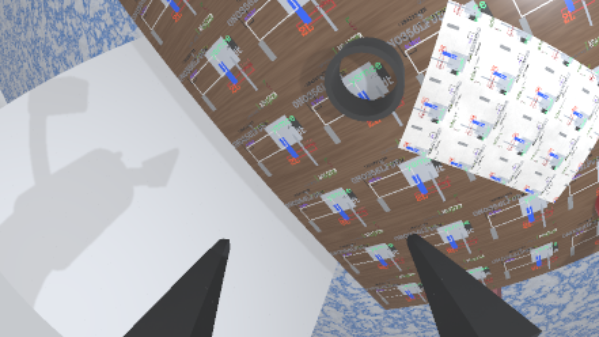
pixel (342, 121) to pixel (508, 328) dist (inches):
14
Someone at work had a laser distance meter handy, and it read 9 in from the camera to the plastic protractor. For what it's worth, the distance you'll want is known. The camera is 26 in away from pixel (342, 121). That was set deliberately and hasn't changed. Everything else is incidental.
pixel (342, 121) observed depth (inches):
26
